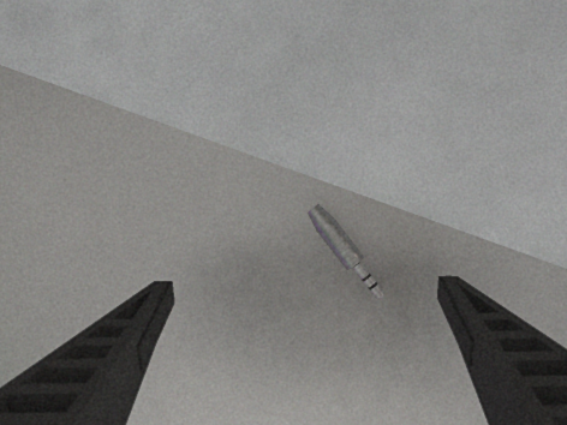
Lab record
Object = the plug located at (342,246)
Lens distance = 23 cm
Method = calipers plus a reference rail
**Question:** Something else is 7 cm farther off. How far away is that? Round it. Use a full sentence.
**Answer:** That would be 30 cm.

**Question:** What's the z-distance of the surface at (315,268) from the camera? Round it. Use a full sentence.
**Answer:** Relative to the camera, the surface at (315,268) sits at a depth of 24 cm.

